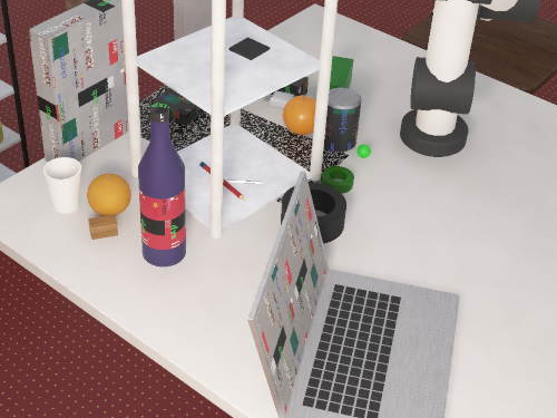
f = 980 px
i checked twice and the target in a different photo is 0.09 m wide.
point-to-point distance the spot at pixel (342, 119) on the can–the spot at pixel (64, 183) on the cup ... 0.55 m.
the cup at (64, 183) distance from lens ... 1.71 m.
